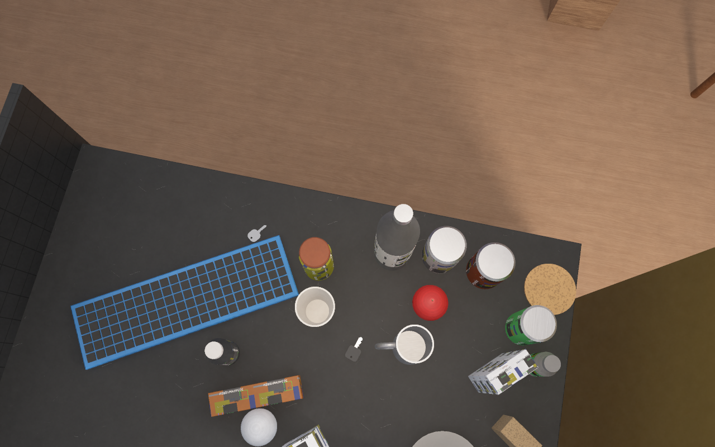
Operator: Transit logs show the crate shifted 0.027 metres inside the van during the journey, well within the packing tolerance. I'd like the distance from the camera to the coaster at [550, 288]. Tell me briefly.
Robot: The camera sees the coaster at [550, 288] at a depth of 1.217 metres.
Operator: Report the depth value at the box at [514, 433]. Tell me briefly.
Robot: The depth of the box at [514, 433] is 1.078 metres.
